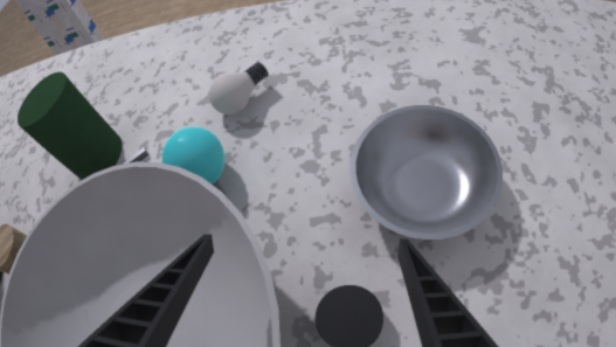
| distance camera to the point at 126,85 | 31 centimetres. |
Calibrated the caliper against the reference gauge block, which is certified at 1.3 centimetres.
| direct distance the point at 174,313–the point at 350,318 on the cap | 9 centimetres. |
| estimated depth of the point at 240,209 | 22 centimetres. |
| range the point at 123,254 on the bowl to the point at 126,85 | 17 centimetres. |
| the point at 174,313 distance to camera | 10 centimetres. |
